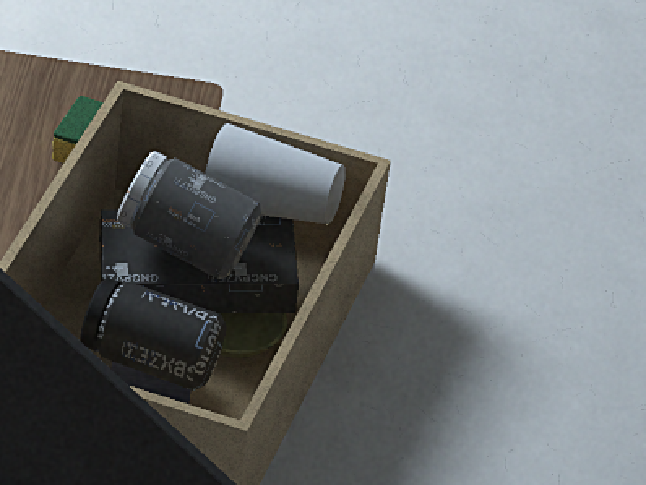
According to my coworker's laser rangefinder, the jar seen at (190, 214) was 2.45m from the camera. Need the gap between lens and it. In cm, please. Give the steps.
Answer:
Depth = 245.0 cm (given)
So the depth is 245.0 cm.
